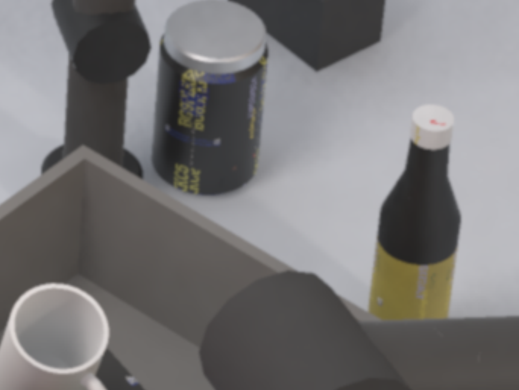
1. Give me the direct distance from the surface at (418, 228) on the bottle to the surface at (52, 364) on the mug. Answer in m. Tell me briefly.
Roughly 0.29m in a straight line.
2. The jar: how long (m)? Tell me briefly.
Roughly 0.16m.
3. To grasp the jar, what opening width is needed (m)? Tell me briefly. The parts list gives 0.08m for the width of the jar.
0.08m wide.
